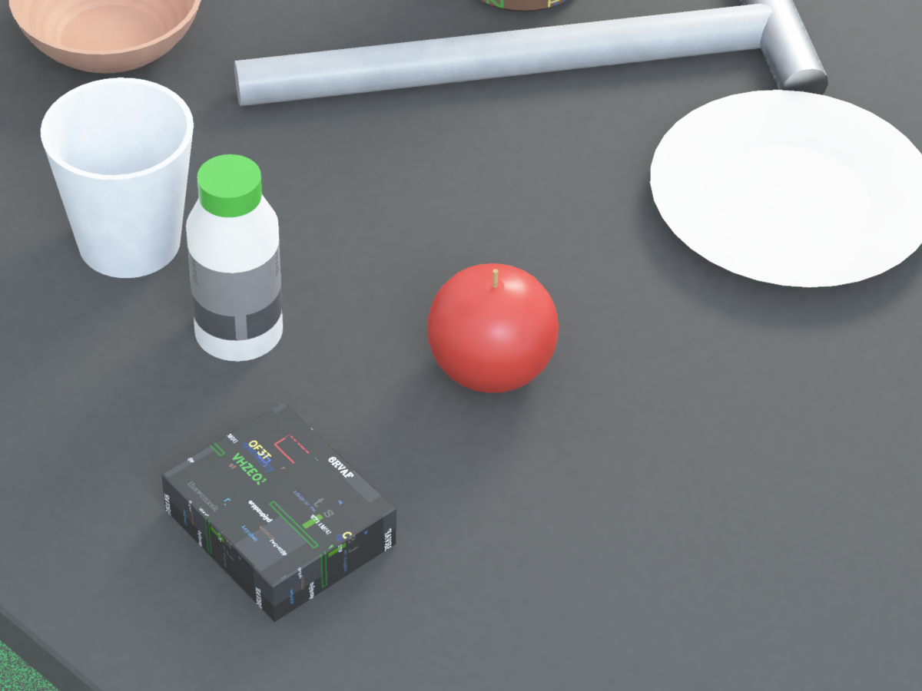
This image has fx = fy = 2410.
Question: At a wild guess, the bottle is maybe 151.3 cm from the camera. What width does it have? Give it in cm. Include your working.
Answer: Distance ≈ 116.1 cm
Opposite edges: (189, 260), (279, 254)
Size in the image = √((279 - 189)² + (260 - 254)²) = 90 px
Physical size = distance · size in the image / focal length = 116.1 · 90 / 2410 = 4.3 cm
